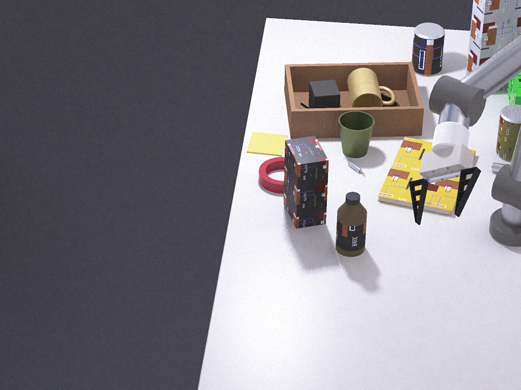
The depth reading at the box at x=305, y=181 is 358 cm.
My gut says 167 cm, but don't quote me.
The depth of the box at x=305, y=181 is 358 cm.
